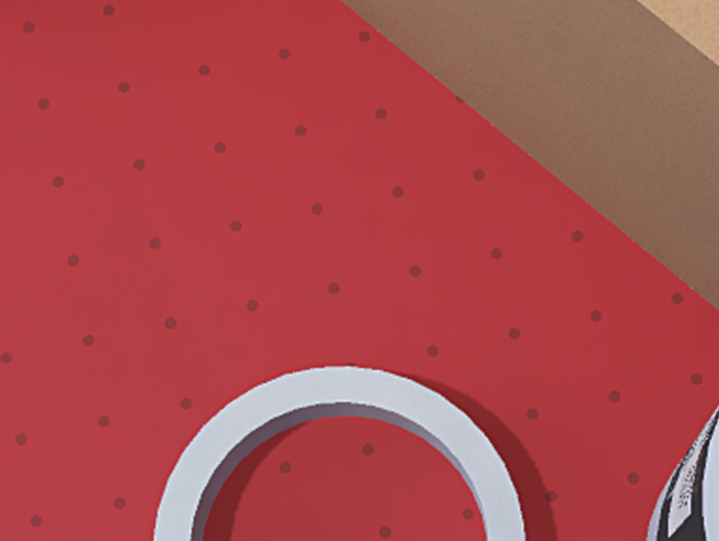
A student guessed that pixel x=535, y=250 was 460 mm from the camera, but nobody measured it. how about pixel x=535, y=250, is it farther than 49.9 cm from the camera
Yes.

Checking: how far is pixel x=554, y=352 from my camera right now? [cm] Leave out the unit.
60.3

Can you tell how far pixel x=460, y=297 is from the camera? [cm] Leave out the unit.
60.8

